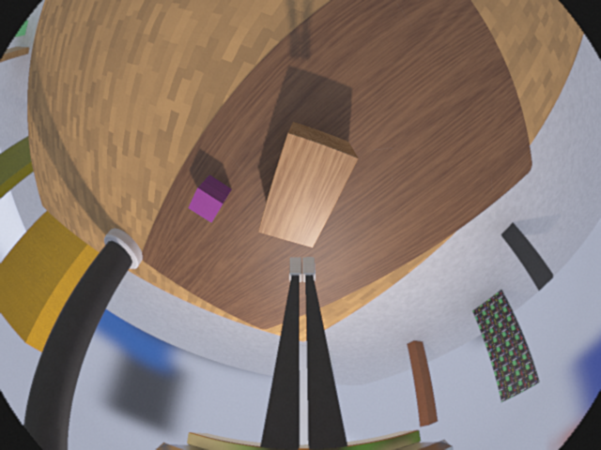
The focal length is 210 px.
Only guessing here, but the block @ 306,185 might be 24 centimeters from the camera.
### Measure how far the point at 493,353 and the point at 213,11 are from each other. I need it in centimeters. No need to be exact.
307 centimeters

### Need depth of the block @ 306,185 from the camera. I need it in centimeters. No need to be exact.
17 centimeters

